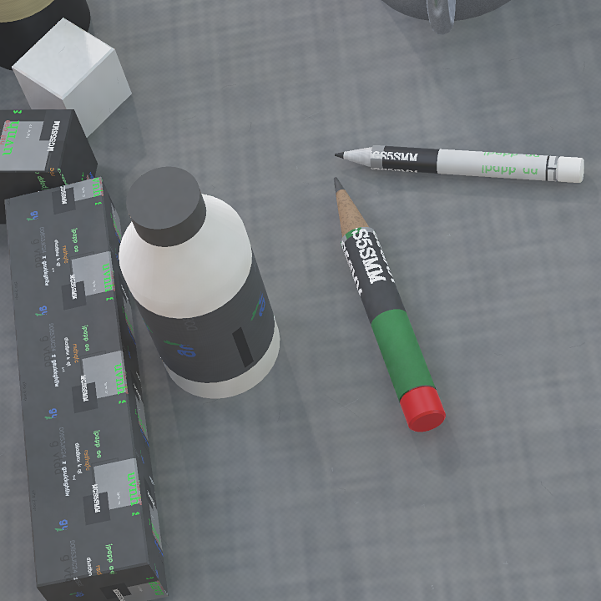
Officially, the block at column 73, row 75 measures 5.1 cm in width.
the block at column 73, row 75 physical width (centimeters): 5.1
